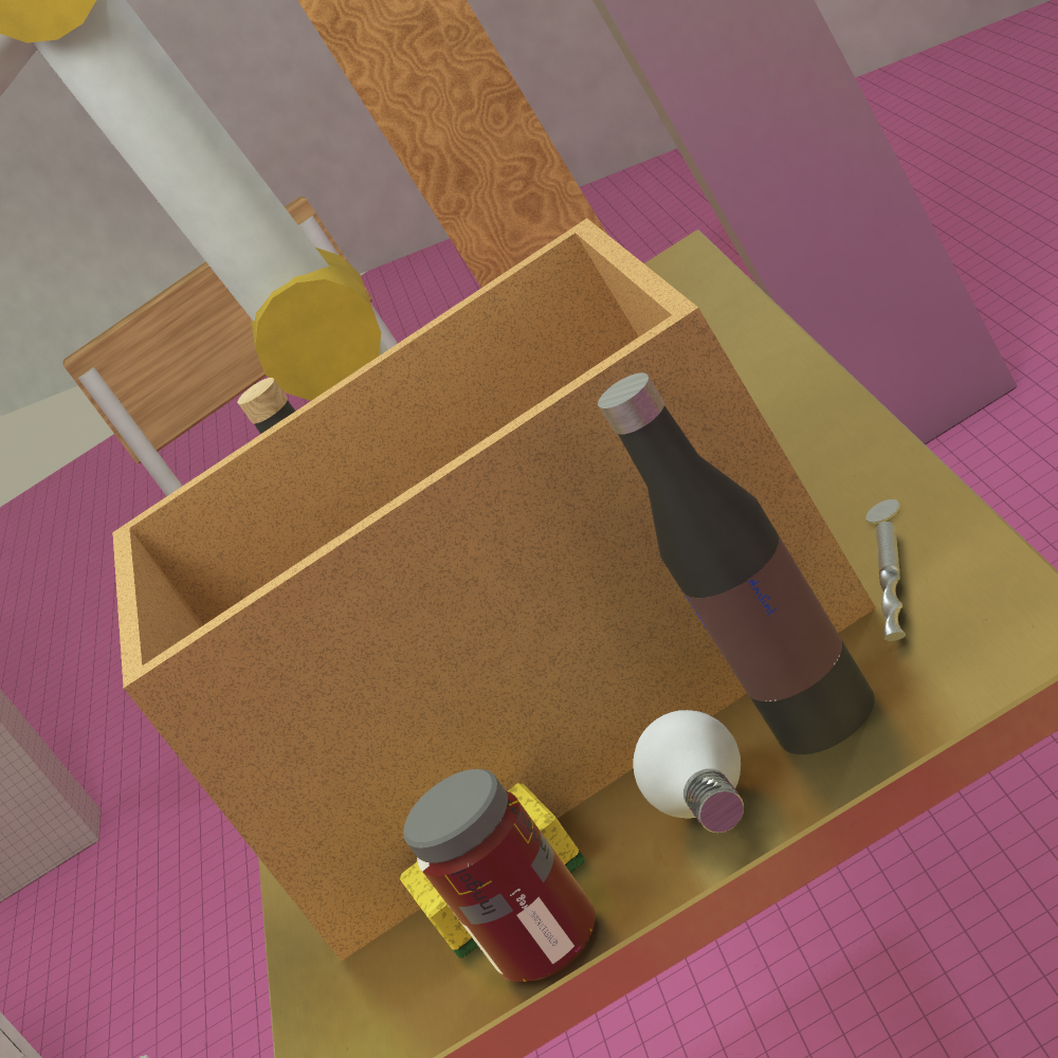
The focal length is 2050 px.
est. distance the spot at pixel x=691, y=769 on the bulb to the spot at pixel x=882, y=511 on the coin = 28.2 centimeters
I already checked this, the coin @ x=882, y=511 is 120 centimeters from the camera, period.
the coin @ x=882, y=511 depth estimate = 120 centimeters
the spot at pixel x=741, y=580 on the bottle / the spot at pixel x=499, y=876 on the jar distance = 18.4 centimeters
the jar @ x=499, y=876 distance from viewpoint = 97.7 centimeters
